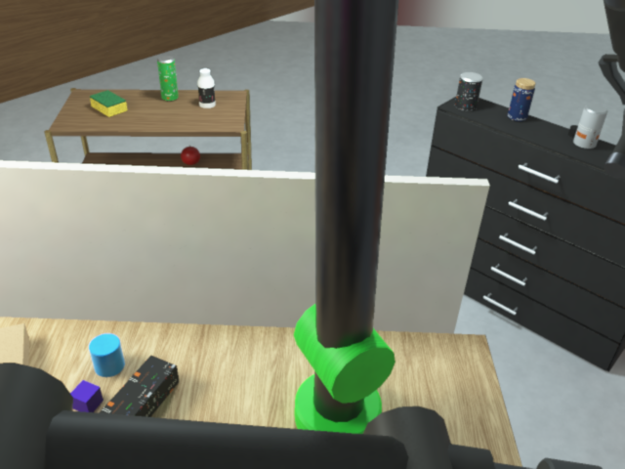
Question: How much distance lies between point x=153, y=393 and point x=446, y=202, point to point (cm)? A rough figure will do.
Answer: Just about 57 centimeters.

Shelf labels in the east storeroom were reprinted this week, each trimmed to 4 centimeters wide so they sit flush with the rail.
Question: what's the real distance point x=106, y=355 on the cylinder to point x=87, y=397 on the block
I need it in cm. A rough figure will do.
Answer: It's about 6 centimeters.

